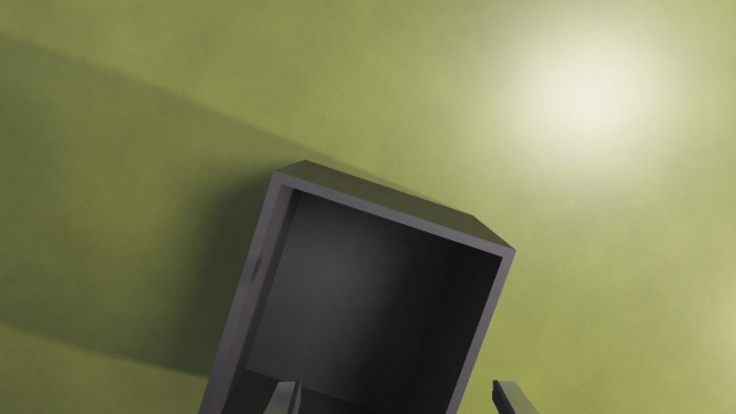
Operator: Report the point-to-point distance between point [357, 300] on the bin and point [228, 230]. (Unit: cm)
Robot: 6.9
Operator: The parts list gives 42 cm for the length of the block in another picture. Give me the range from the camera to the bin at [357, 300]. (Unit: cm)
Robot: 28.3
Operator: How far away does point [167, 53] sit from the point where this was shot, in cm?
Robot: 27.4
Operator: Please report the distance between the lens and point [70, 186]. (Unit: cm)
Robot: 28.1
